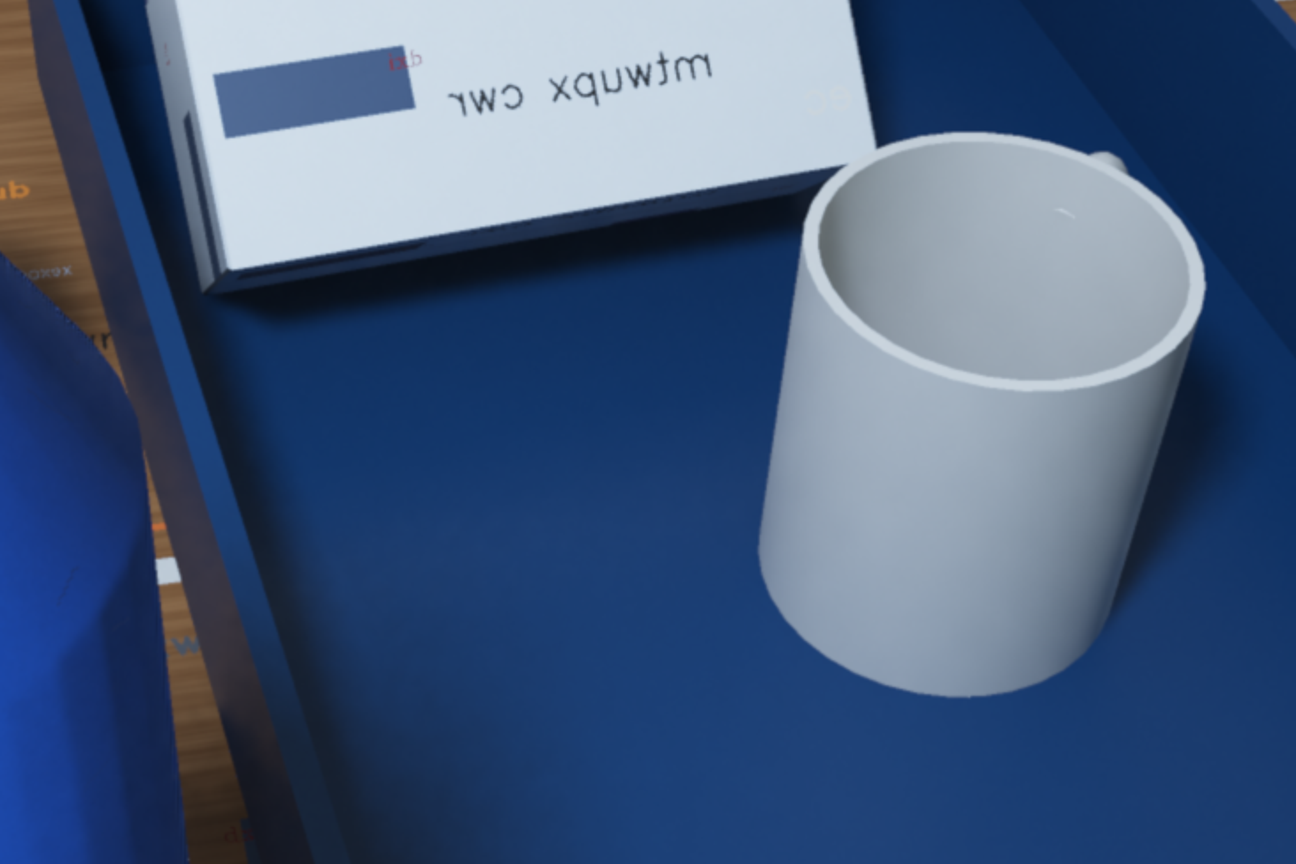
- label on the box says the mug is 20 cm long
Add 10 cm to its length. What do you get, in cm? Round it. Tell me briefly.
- That comes to 30 cm.
